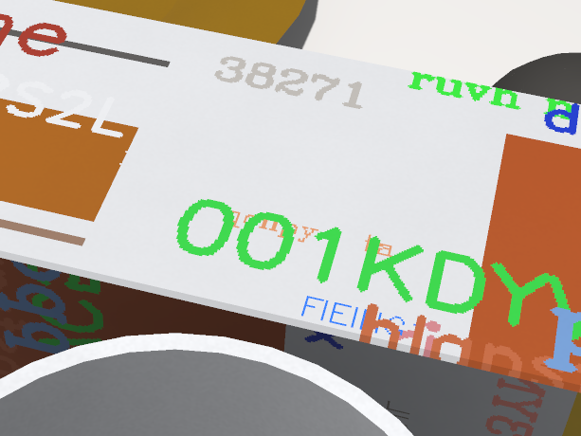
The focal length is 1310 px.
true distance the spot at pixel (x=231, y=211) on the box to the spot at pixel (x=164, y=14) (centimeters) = 18
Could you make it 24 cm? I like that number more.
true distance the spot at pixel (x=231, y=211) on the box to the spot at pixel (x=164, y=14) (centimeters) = 18
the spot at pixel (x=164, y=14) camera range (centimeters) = 39
